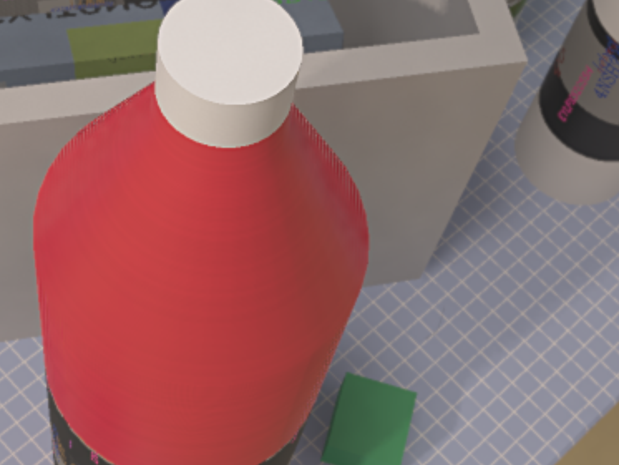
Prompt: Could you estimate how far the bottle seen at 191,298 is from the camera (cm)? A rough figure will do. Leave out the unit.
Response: 30

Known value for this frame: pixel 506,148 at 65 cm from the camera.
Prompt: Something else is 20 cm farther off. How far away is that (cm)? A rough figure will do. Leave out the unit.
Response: 85

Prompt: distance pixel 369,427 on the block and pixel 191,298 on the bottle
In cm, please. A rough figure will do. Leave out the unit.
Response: 26

